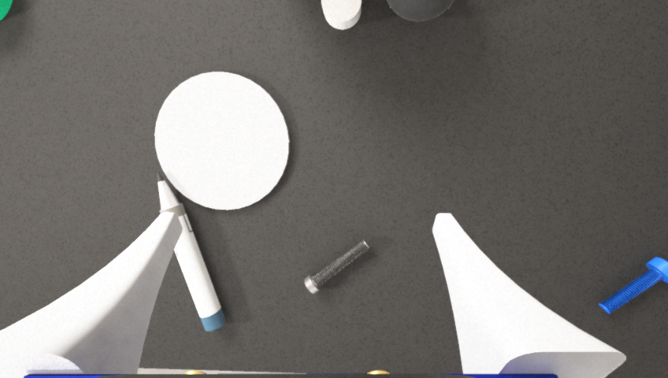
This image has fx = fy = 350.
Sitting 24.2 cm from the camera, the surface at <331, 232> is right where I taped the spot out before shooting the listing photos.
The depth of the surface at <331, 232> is 24.2 cm.
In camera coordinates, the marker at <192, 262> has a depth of 23.8 cm.
